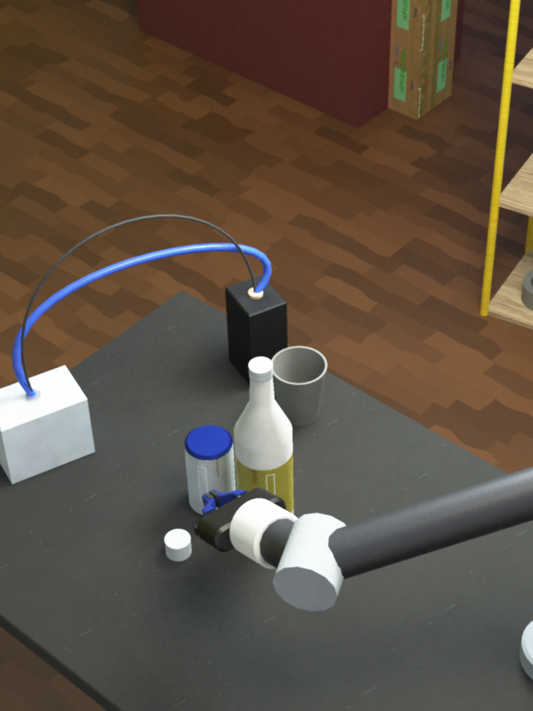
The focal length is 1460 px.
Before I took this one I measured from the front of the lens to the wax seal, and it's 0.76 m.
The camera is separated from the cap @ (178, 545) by 1.96 m.
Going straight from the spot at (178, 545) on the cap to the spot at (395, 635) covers 0.32 m.
